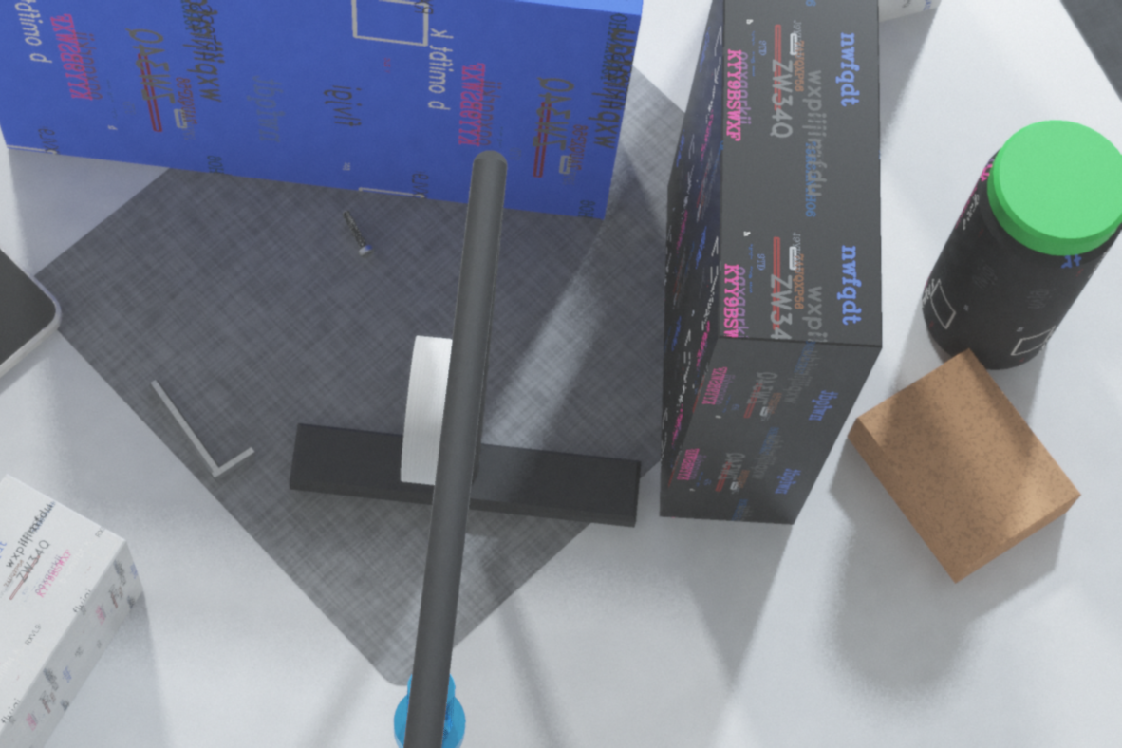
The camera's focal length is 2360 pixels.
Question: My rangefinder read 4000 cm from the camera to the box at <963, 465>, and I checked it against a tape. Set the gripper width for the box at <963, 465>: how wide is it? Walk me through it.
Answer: 4000 cm can't be right, so I'll go by the picture.
Distance from the camera: about 108.5 cm
Opposite edges: (901, 509), (1022, 419)
Span in pixels = sqrt((1022 - 901)^2 + (509 - 419)^2) = 151 px
True span = distance from the camera * span in pixels / focal length = 108.5 * 151 / 2360 = 6.9 cm
